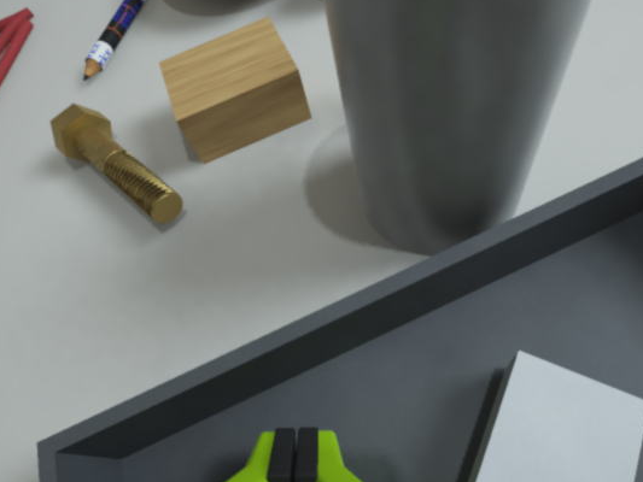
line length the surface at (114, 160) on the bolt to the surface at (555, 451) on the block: 205mm.
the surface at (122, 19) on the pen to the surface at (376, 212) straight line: 228mm.
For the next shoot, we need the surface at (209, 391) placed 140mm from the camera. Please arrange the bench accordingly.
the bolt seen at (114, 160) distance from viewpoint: 209mm.
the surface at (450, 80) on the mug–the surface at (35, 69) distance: 297mm.
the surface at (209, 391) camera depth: 139mm.
